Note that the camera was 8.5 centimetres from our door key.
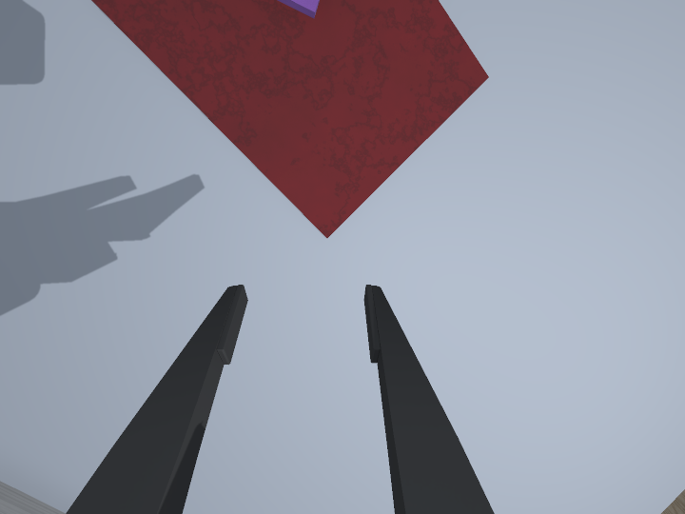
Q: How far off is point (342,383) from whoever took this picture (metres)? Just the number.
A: 0.345
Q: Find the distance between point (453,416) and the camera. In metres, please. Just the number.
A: 0.384
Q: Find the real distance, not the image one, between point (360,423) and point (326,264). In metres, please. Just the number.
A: 0.208
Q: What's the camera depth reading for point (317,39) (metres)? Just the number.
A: 0.275
